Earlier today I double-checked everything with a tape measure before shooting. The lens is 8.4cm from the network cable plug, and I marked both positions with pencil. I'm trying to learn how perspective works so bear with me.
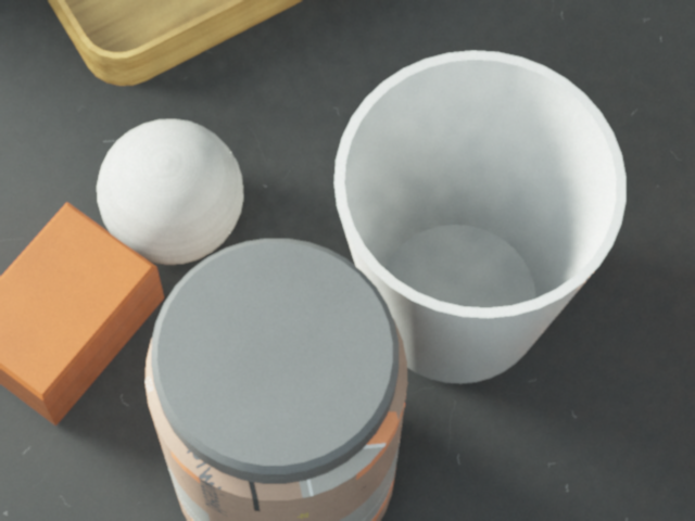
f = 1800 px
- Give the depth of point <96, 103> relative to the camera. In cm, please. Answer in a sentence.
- Point <96, 103> sits about 69.2cm away.
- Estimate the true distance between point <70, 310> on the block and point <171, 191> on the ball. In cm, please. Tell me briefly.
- Somewhere around 5.4cm.
